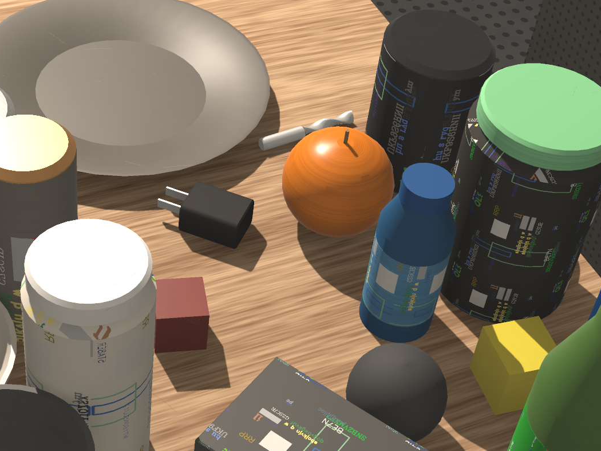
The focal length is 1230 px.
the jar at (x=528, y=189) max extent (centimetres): 16.2
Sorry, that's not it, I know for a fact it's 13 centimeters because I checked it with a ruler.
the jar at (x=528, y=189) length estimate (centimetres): 13
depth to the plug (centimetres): 62.8
